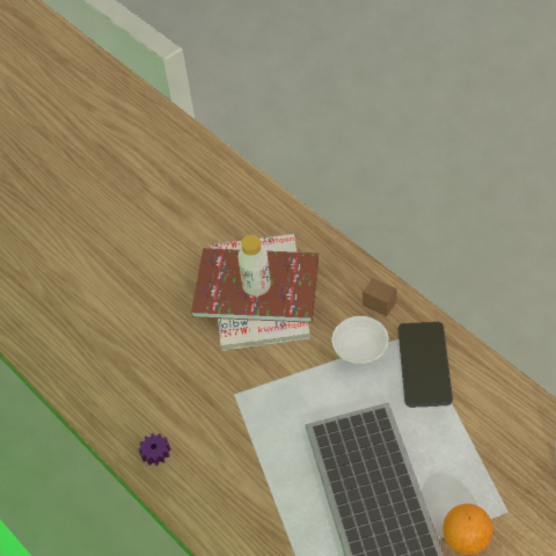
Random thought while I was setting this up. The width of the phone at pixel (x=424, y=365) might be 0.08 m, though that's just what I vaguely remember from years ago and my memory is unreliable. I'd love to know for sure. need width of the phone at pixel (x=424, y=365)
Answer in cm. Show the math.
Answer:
Depth ≈ 163.9 cm
Opposite edges: (401, 367), (447, 362)
Span in pixels = √((447 − 401)² + (367 − 362)²) = 46 px
Focal length ≈ 1060 px
Real span = depth × span in pixels / focal length = 163.9 × 46 / 1060 = 7.1 cm
